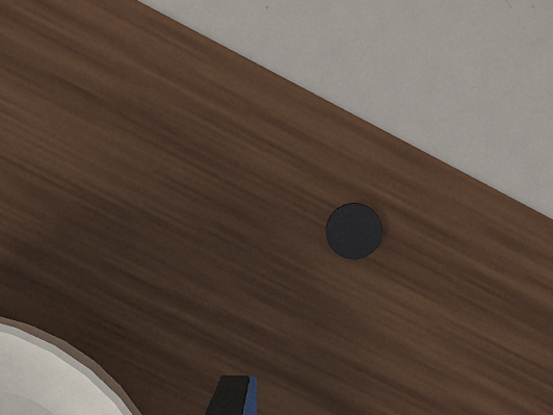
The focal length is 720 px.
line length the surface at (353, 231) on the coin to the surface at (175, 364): 4 inches
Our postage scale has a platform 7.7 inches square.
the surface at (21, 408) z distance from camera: 13.1 inches
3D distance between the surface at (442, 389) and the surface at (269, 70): 6.4 inches
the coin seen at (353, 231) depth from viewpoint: 12.4 inches
